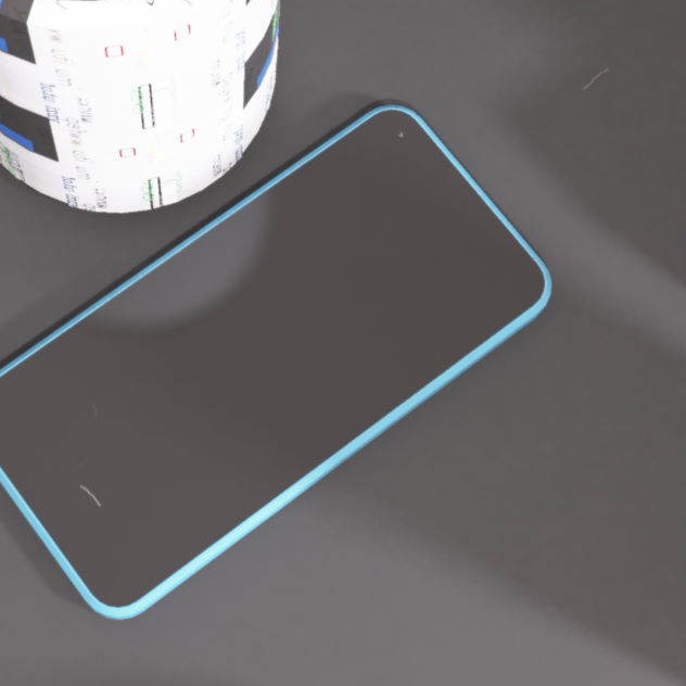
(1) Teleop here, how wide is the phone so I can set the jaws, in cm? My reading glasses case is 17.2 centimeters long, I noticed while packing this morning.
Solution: 7.3
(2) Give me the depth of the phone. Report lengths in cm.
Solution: 47.4
